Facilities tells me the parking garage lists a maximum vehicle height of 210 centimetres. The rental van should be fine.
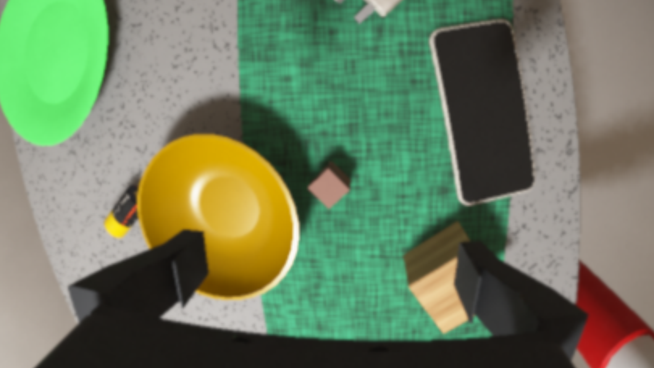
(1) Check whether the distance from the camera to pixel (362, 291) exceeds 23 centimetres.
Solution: yes
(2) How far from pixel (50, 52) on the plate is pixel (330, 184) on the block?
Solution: 32 centimetres
